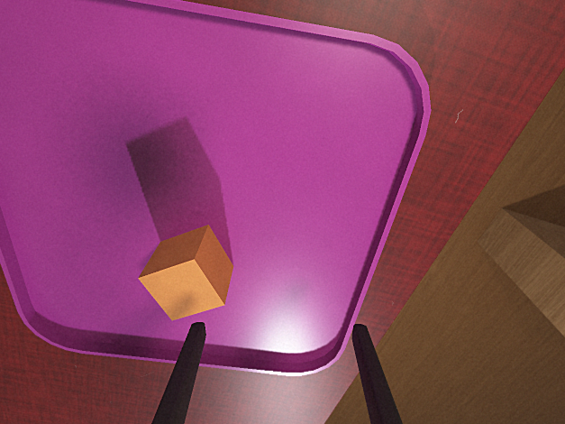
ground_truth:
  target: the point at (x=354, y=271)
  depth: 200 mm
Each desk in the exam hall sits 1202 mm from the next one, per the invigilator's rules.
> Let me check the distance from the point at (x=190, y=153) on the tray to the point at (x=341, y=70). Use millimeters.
Approximately 84 mm
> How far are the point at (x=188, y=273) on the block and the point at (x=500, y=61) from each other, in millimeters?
Approximately 177 mm
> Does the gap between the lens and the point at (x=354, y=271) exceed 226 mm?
No
